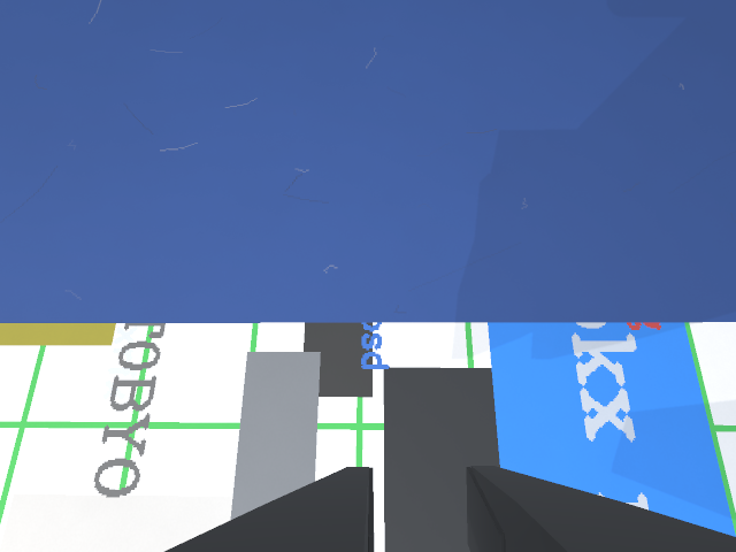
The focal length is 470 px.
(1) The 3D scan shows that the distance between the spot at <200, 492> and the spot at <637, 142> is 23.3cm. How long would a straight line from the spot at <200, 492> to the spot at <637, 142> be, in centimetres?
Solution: Straight-line distance, the spot at <200, 492> to the spot at <637, 142>: 23.3cm.
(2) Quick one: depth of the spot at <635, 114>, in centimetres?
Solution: The camera is separated from the spot at <635, 114> by 22cm.
